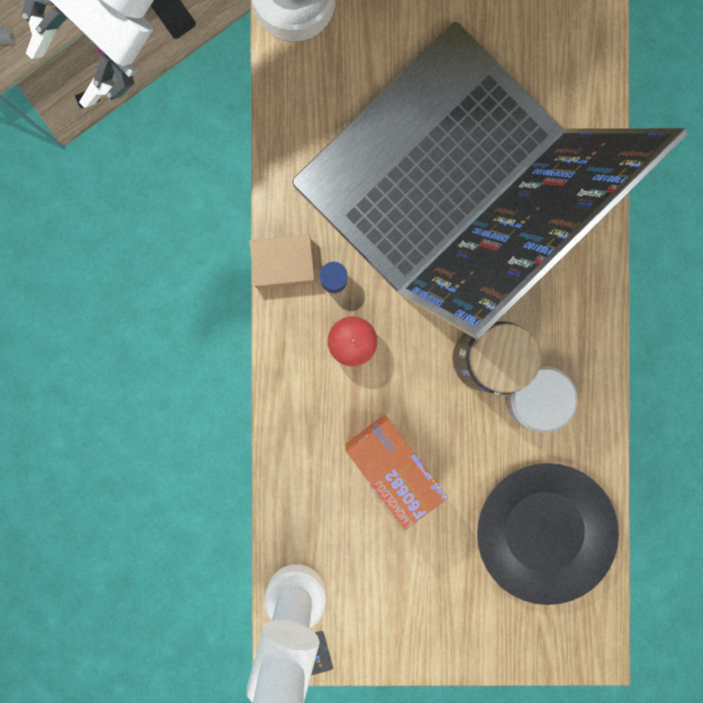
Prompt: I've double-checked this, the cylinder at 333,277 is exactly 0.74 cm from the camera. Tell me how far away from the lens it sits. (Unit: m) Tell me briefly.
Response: That 0.74 cm doesn't fit this picture. I'd estimate 0.743 m.

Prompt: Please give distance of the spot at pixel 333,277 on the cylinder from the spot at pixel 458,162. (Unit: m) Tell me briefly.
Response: About 0.227 m, straight-line.

